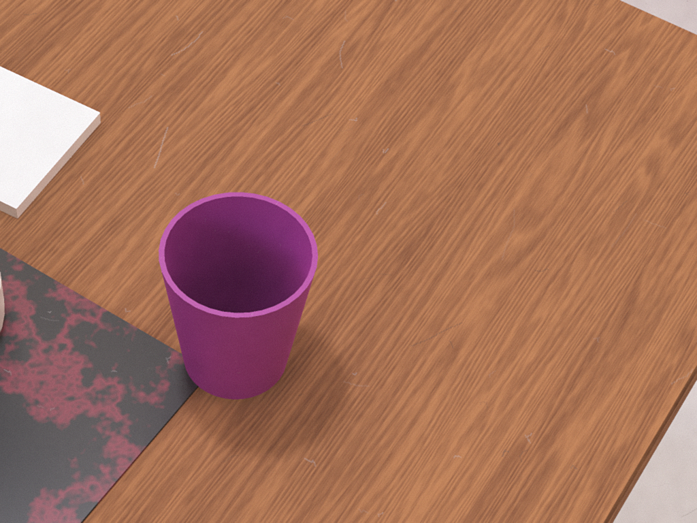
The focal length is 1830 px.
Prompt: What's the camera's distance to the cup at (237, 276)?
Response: 41.5 in

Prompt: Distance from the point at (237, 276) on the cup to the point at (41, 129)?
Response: 7.3 in

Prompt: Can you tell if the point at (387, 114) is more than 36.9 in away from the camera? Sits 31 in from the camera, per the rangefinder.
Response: No

